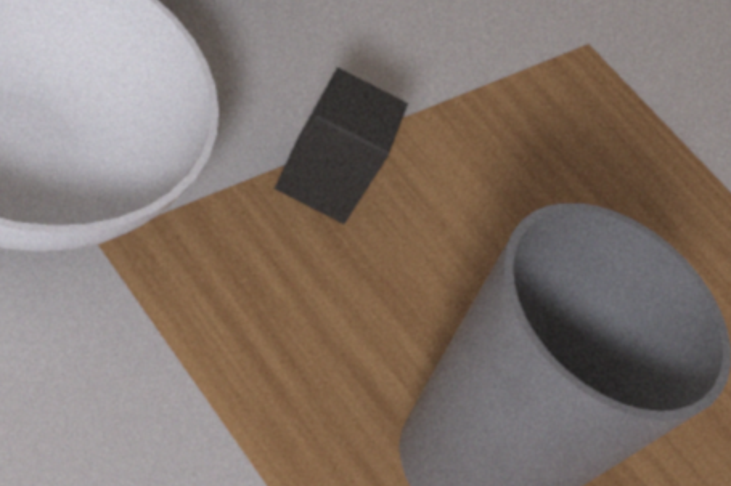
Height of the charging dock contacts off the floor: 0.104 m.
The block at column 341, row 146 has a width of 0.034 m.
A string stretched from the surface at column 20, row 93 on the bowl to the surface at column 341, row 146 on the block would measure 0.13 m.
